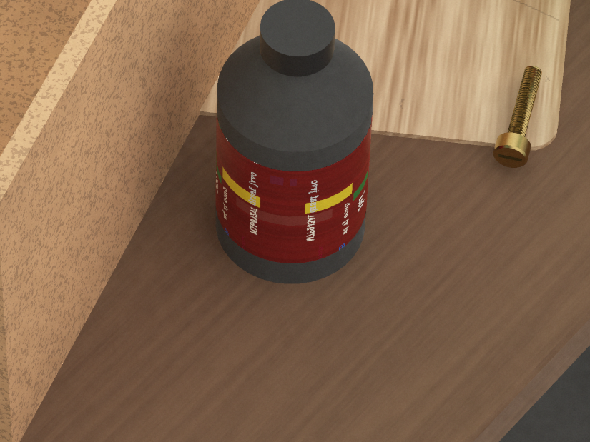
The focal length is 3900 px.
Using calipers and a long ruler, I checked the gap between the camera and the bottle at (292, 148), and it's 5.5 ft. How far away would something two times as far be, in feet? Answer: 11 ft
